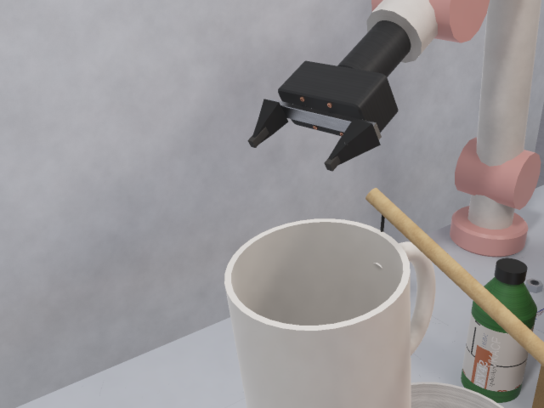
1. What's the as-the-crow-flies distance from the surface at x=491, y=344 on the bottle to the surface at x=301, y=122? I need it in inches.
The surface at x=491, y=344 on the bottle and the surface at x=301, y=122 are 11.6 inches apart.
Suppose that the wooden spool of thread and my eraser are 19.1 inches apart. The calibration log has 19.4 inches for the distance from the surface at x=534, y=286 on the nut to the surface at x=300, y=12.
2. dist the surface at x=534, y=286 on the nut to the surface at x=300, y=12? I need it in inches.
The surface at x=534, y=286 on the nut and the surface at x=300, y=12 are 19.4 inches apart.
